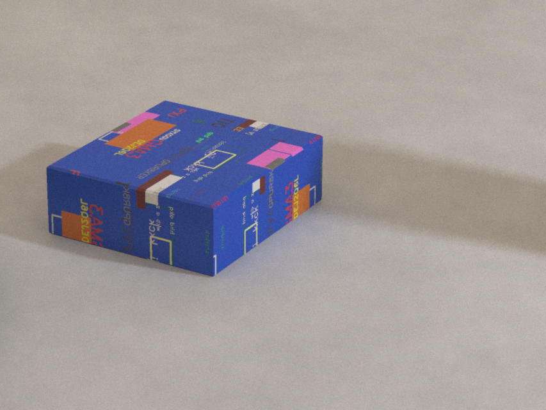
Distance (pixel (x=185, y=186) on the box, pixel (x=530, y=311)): 5 inches
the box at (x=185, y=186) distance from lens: 28.6 inches
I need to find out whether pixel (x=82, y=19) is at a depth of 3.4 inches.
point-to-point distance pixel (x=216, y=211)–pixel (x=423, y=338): 3.4 inches
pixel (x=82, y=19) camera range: 38.4 inches
